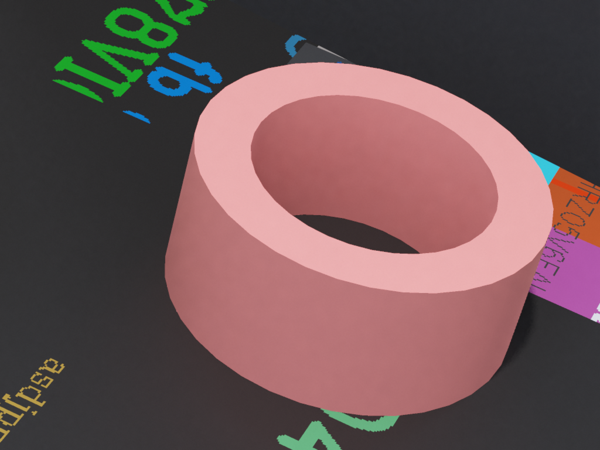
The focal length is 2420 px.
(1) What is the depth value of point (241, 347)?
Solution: 70.5 cm
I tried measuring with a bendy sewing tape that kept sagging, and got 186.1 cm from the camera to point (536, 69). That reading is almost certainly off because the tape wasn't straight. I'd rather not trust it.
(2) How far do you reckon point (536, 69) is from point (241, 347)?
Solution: 17.2 cm
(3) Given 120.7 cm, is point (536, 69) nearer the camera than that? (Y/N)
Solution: Y
